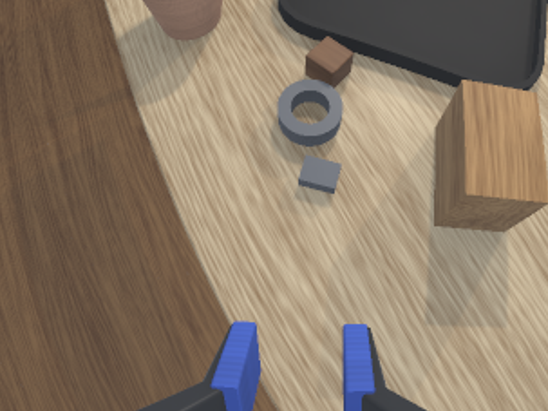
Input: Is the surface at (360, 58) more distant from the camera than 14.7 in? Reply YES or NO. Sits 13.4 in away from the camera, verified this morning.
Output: NO
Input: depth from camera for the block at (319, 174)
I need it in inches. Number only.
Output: 11.8
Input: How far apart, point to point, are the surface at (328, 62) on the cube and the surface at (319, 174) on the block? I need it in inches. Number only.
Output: 3.4
